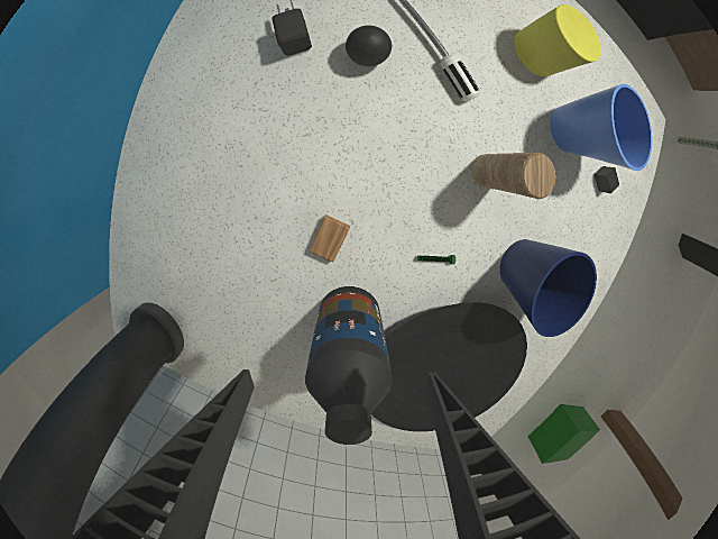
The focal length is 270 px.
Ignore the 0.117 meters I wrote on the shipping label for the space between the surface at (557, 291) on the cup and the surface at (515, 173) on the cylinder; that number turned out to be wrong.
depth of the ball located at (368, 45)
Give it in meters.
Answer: 0.159
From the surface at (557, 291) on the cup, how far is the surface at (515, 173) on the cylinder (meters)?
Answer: 0.163
